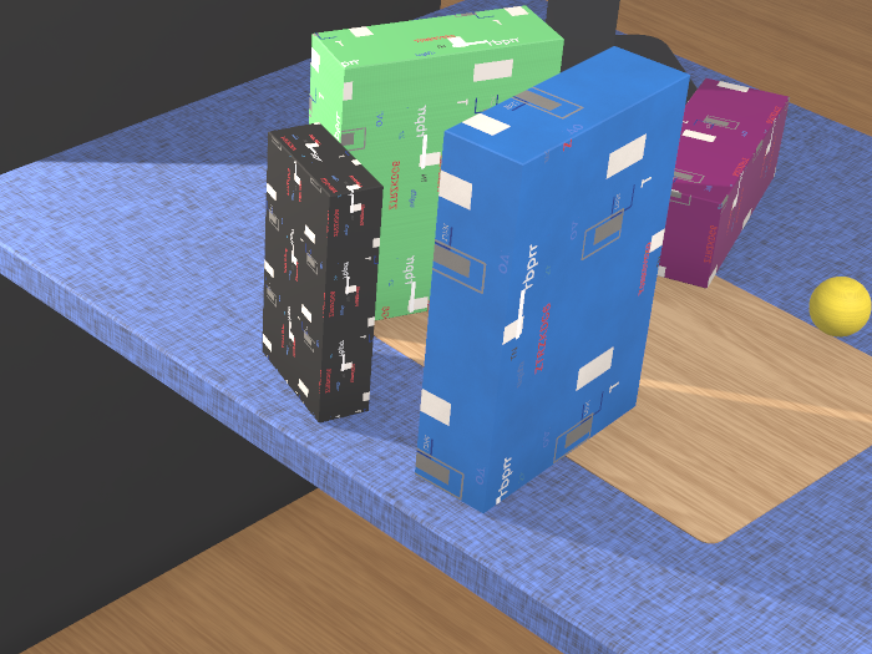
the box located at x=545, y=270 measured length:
0.27 metres.
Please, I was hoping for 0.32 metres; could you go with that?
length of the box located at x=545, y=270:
0.27 metres.
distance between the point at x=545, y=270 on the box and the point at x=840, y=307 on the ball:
0.33 metres.
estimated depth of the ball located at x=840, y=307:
1.34 metres.
